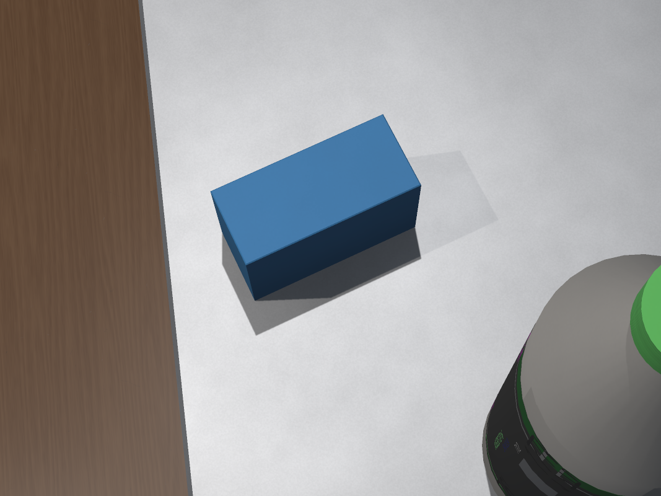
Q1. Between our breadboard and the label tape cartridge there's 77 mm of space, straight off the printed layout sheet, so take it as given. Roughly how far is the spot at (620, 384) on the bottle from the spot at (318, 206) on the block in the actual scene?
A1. They're about 171 mm apart.

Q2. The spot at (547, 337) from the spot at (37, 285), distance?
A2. 864 mm or so.

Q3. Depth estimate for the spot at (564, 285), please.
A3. About 372 mm from the camera.

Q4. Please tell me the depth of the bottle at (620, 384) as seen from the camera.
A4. The camera is 334 mm from the bottle at (620, 384).

